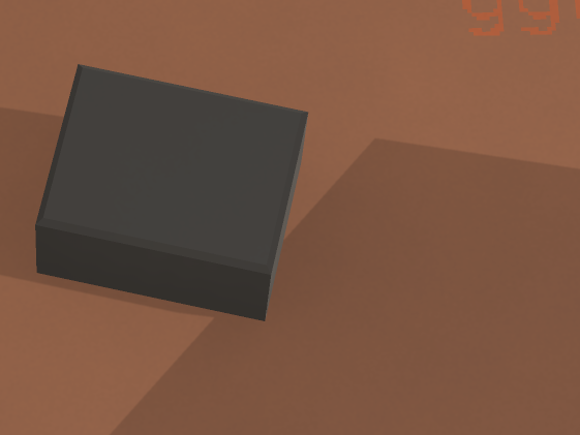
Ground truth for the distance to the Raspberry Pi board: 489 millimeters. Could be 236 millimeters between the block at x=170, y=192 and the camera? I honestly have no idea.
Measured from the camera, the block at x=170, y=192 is 451 millimeters away.
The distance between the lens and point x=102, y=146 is 454 millimeters.
